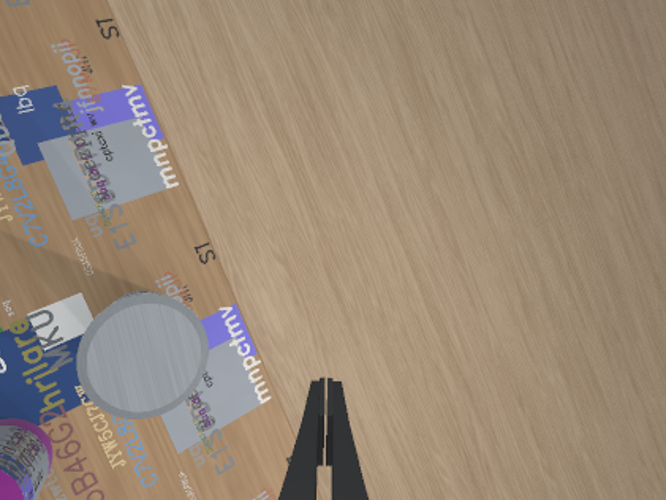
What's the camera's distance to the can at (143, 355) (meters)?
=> Around 0.179 m
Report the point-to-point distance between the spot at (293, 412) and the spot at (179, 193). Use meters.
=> Around 0.963 m
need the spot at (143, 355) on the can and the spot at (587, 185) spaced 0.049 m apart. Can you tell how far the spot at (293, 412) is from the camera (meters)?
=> Around 1.154 m
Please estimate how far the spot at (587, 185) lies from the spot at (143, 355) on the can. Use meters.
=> Around 1.95 m
